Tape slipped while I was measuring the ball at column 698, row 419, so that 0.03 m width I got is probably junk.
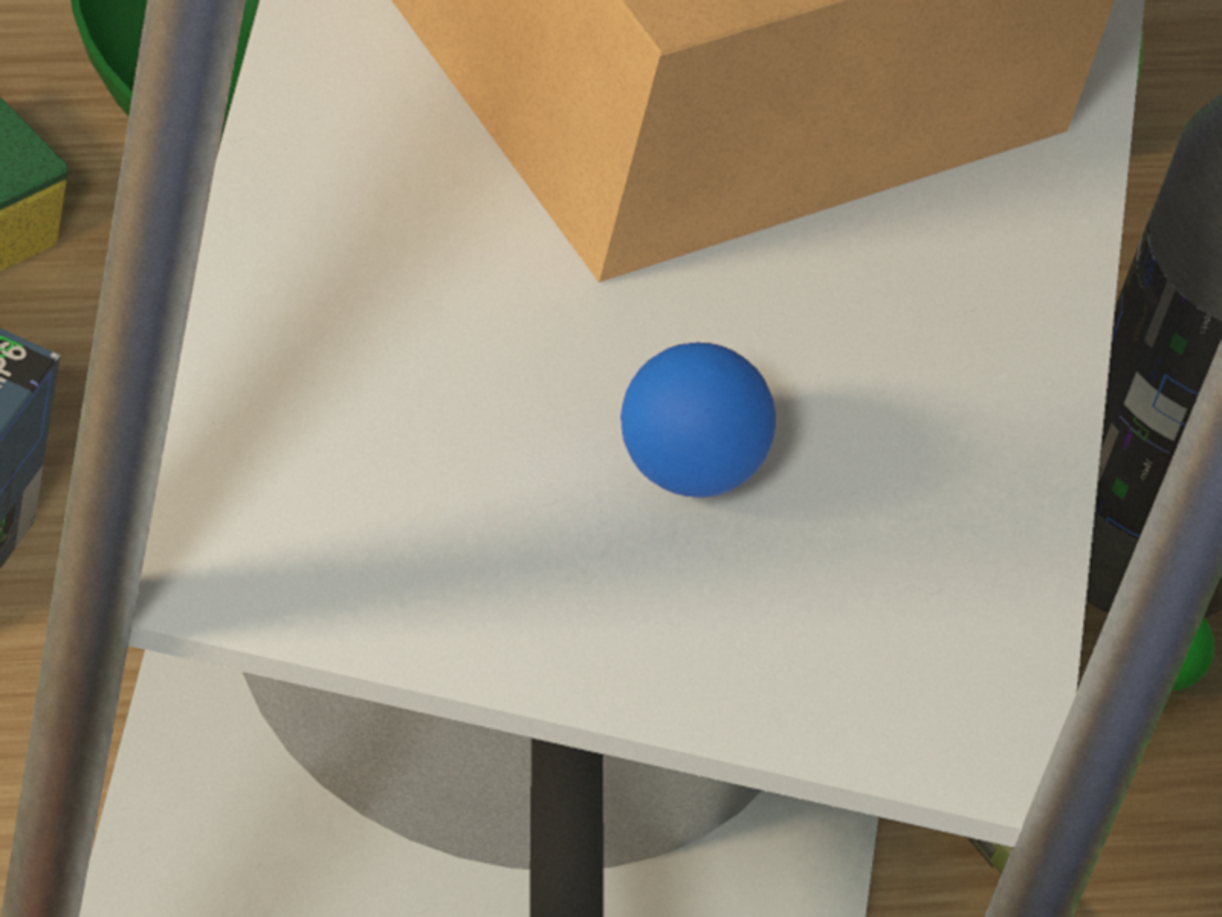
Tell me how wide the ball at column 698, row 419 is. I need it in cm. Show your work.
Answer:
Depth: about 127.9 cm
Endpoints: (620, 420), (775, 420)
Size in the image = 775 - 620 = 155 px
Focal length: about 5040 px
True size = depth * size in the image / focal length = 127.9 * 155 / 5040 = 3.9 cm
